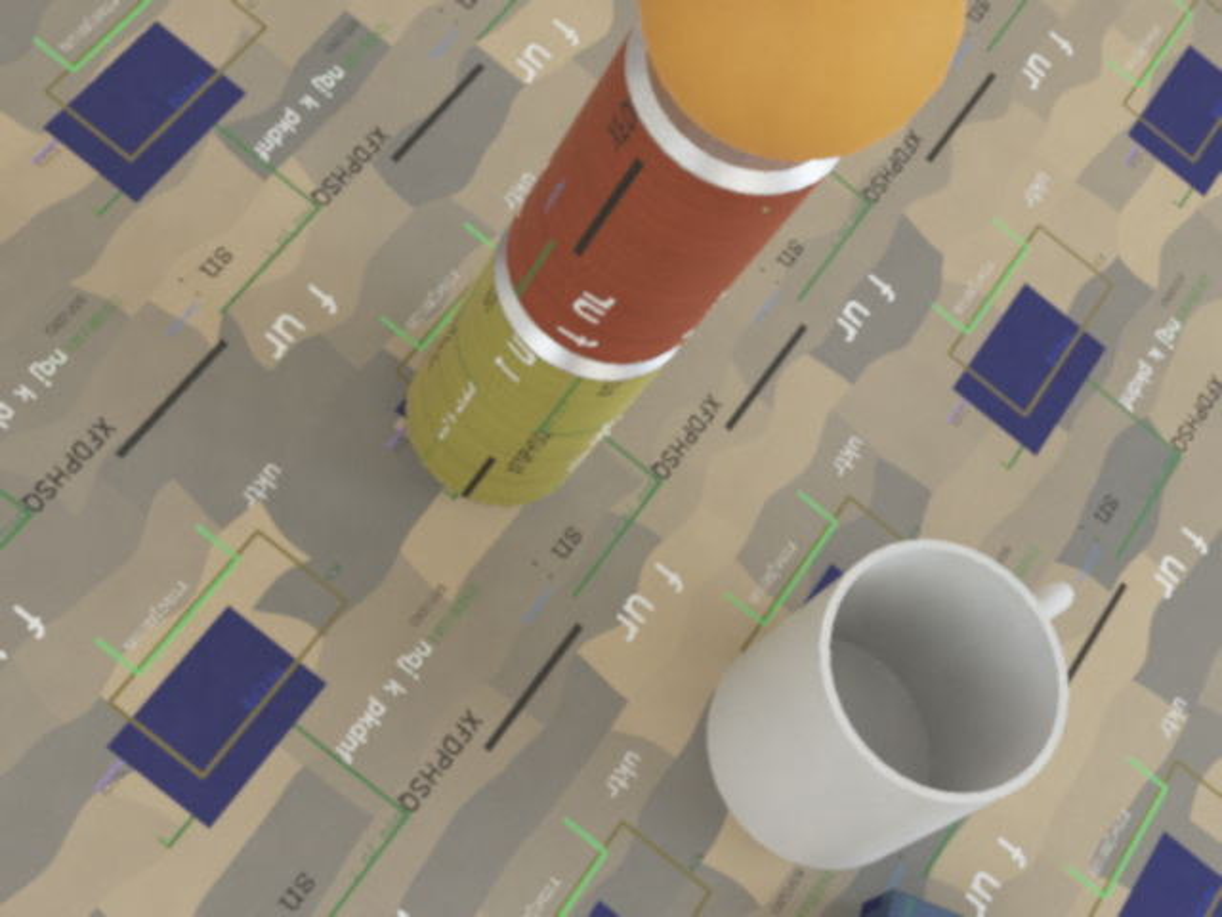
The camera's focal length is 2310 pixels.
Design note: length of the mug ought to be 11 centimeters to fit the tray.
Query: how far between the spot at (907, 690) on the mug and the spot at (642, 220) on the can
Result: 27.4 centimeters.
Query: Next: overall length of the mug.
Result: 13.2 centimeters.
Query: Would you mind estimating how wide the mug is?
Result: 8.3 centimeters.
